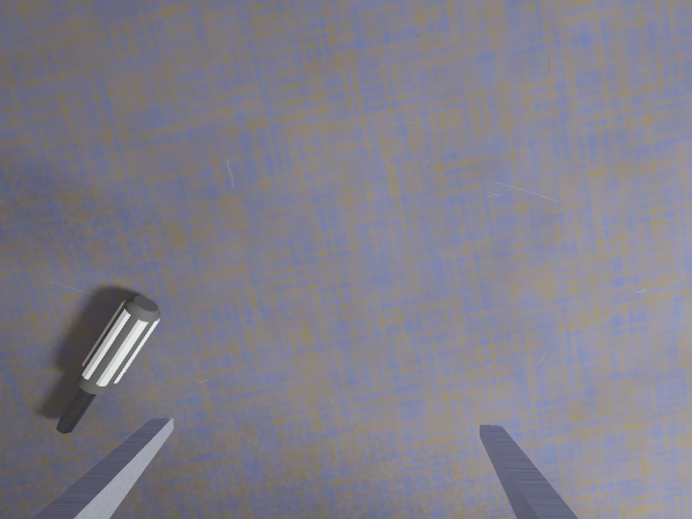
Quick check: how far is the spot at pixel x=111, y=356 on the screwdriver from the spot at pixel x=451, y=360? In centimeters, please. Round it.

A straight line from the spot at pixel x=111, y=356 on the screwdriver to the spot at pixel x=451, y=360 would be 19 cm long.

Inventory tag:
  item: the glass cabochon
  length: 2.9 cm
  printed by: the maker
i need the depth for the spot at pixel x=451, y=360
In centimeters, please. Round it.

The spot at pixel x=451, y=360 has a depth from the camera of 24 cm.

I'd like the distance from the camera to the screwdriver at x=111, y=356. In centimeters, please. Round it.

Seen from the camera, the screwdriver at x=111, y=356 lies at a depth of 22 cm.

